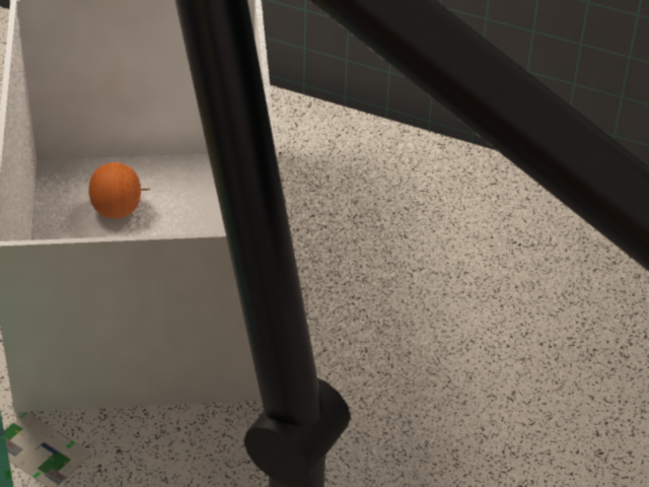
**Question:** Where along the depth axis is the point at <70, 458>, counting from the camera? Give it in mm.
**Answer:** Approximately 1484 mm

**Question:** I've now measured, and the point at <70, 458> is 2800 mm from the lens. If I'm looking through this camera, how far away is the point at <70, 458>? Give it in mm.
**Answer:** 2800 mm

